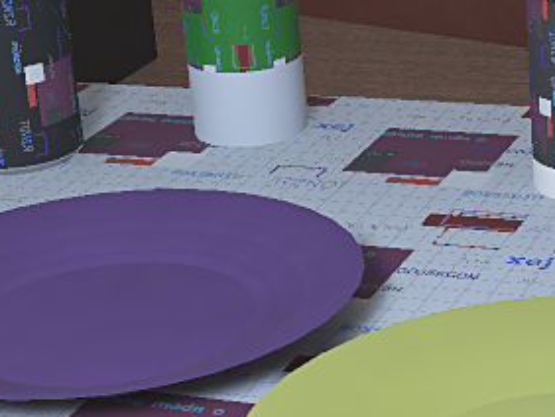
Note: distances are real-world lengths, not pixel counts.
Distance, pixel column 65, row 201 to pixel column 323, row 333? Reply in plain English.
Around 167 mm, point to point.

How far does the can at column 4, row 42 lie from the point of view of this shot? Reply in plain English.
Around 971 mm.

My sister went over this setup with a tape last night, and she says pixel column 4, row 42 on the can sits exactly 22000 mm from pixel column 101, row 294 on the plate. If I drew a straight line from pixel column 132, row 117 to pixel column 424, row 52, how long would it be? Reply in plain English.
I'd say 3090 mm.

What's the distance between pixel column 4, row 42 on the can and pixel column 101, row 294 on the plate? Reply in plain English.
About 191 mm, going by the photo. Is 22000 mm a typo?

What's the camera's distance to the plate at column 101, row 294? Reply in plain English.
The camera is 833 mm from the plate at column 101, row 294.

